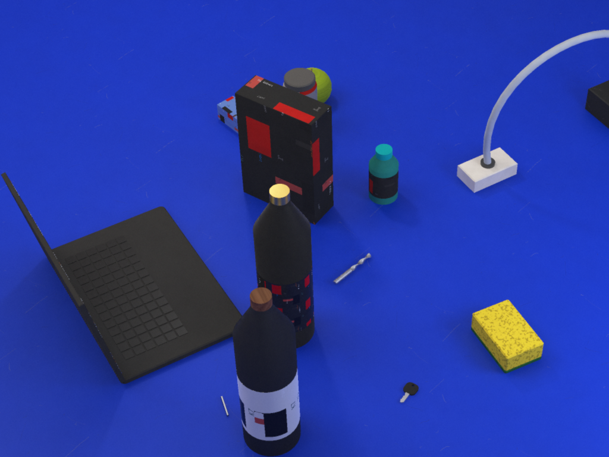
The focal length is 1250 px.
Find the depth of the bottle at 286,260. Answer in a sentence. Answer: The bottle at 286,260 sits 6 feet from the camera.
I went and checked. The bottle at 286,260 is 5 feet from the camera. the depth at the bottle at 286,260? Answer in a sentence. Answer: Measured from the camera, the bottle at 286,260 is 5 feet away.
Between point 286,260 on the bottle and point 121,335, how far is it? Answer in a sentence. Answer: The distance from point 286,260 on the bottle to point 121,335 is 1 foot.
